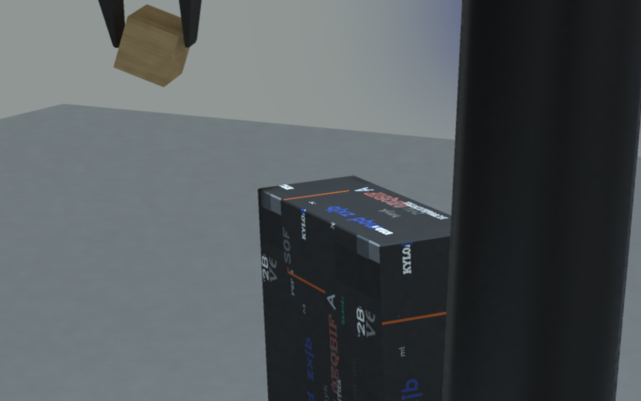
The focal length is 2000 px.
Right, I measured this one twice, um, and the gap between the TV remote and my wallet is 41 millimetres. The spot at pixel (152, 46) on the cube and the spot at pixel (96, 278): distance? Roughly 3787 millimetres
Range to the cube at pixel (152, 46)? Roughly 1115 millimetres
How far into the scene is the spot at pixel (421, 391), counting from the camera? Roughly 1073 millimetres
